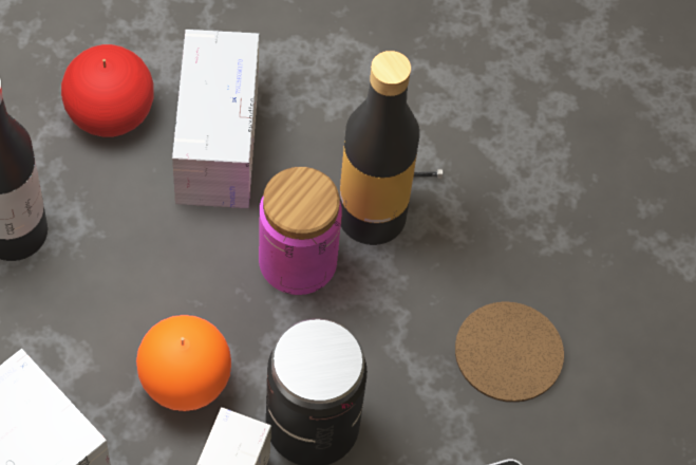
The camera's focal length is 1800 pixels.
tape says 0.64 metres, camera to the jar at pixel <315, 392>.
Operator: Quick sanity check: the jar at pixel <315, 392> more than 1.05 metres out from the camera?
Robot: no
